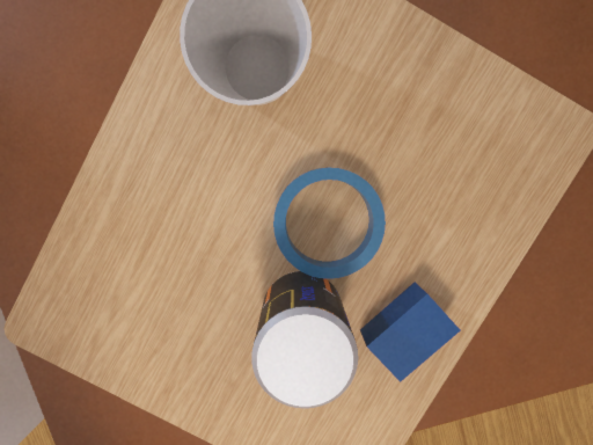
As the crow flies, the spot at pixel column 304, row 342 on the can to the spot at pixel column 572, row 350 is 28.8 cm.
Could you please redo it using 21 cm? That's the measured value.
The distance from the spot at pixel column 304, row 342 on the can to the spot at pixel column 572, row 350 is 21 cm.
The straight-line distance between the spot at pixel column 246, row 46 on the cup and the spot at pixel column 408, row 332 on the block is 20.4 cm.
